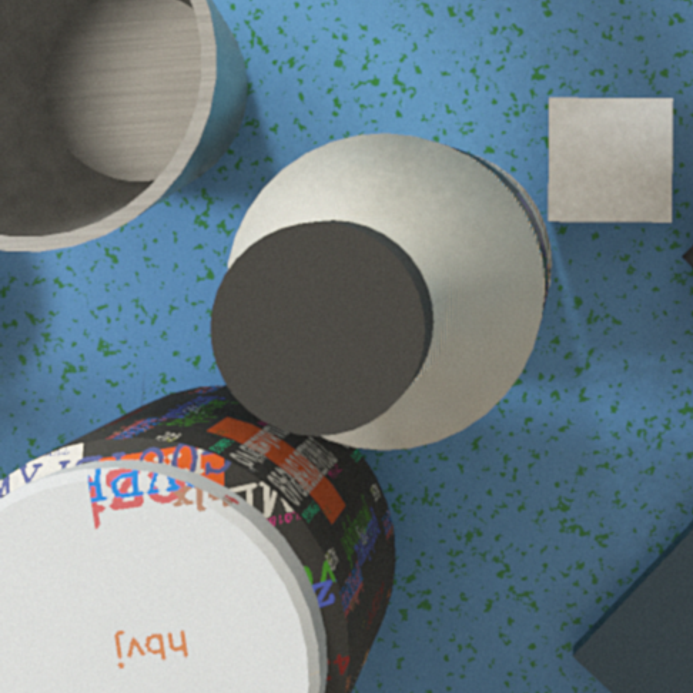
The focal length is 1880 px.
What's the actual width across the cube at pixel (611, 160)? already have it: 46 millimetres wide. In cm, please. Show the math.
Physical span = 4.6 cm (your figure)
So the width is 4.6 cm.
